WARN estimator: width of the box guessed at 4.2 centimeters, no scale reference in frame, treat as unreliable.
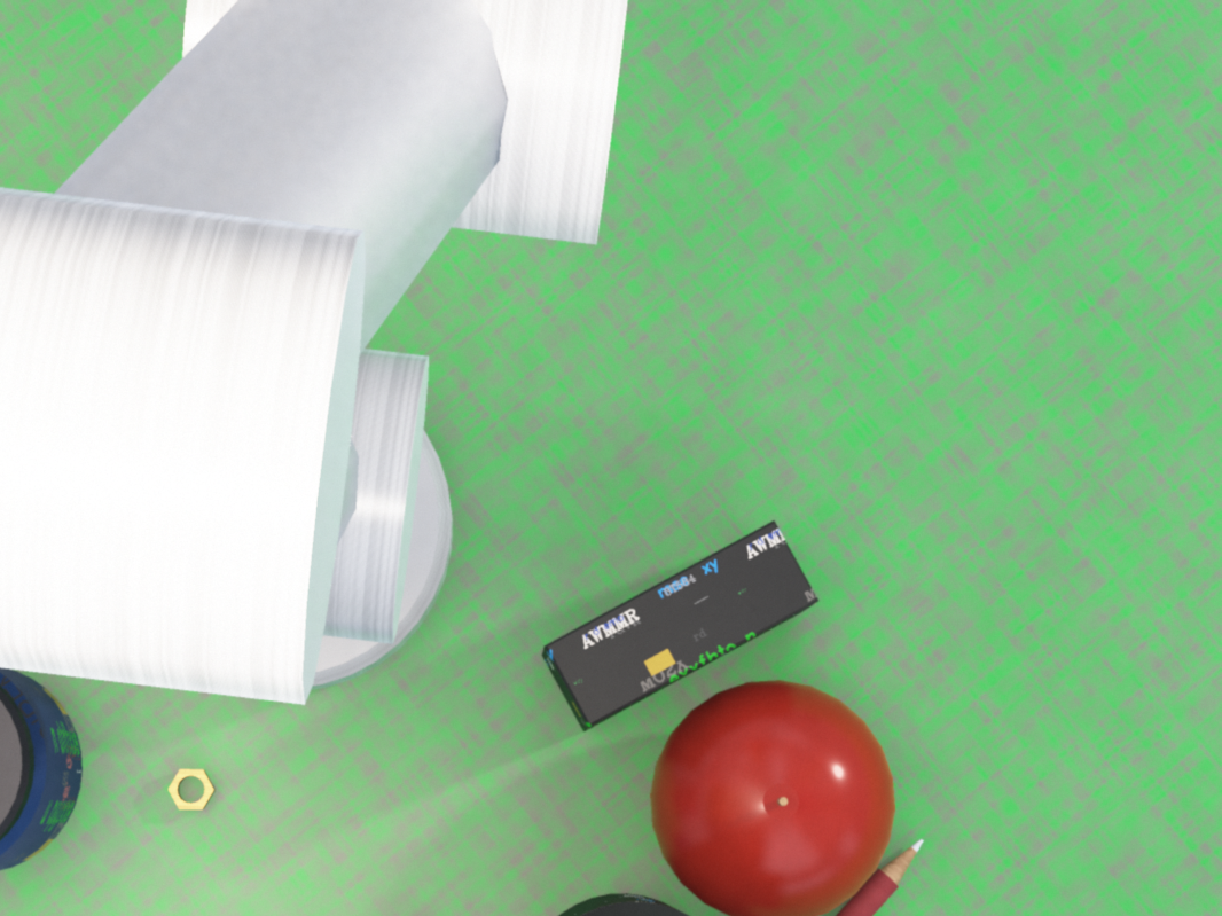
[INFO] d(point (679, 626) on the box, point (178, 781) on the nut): 17.6 centimeters
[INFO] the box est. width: 2.8 centimeters
